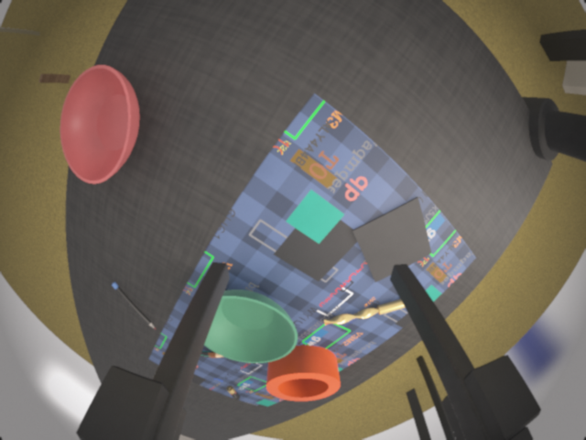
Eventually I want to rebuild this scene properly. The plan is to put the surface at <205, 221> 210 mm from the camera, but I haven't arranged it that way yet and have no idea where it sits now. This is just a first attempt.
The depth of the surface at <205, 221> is 218 mm.
